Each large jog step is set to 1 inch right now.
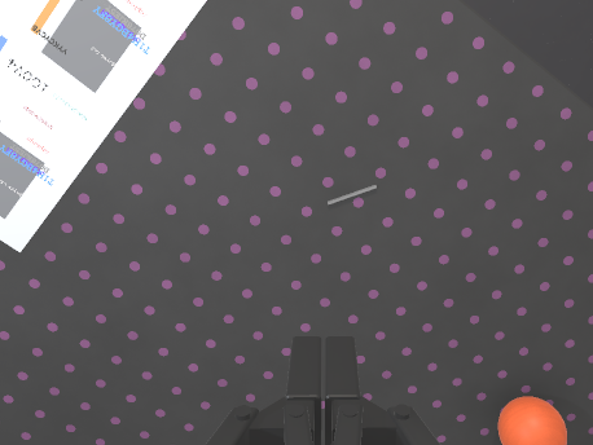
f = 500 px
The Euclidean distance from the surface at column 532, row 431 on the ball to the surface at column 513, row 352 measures 2.5 inches.
